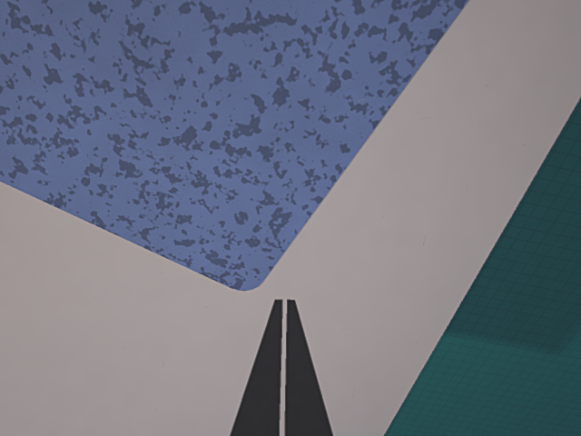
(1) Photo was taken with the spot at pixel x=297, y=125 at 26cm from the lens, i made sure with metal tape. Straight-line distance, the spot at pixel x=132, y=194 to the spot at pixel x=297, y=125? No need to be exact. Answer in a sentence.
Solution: The segment joining the spot at pixel x=132, y=194 and the spot at pixel x=297, y=125 has a length of 14cm.
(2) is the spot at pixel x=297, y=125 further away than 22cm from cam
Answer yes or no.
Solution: yes
